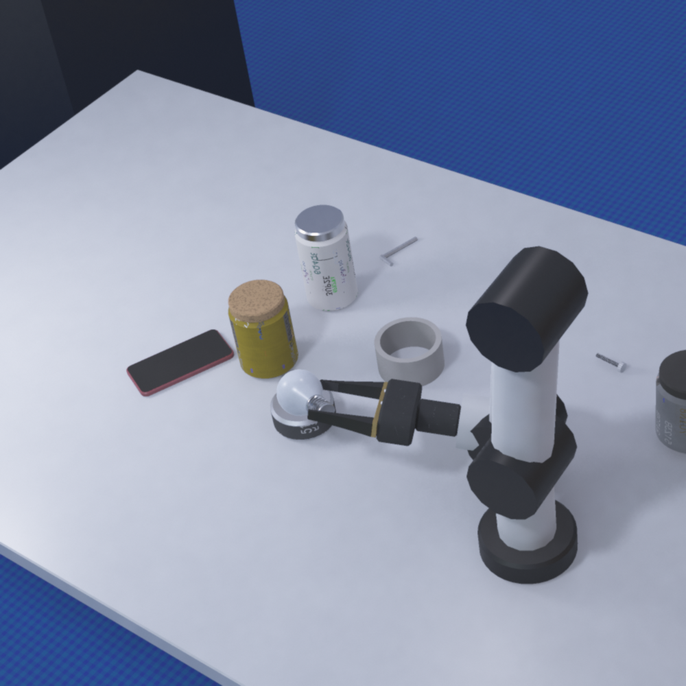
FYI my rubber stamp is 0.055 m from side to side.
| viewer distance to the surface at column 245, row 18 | 4.5 m |
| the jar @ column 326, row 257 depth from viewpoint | 2.1 m |
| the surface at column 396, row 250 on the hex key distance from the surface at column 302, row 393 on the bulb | 0.5 m |
